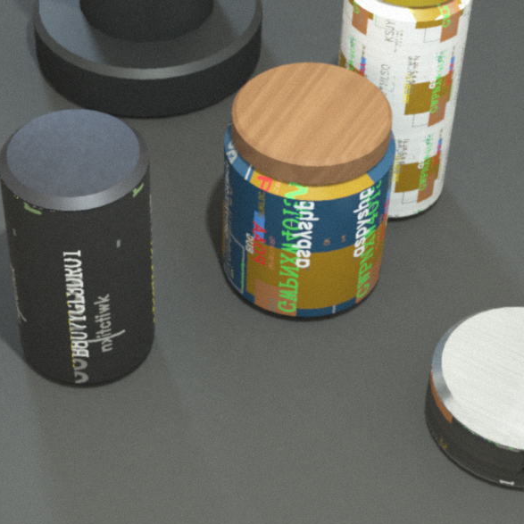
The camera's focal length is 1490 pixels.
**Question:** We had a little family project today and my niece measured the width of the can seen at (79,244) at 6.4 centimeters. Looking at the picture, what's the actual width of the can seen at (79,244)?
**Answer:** 6.4 centimeters

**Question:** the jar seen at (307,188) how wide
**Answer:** around 7.9 centimeters

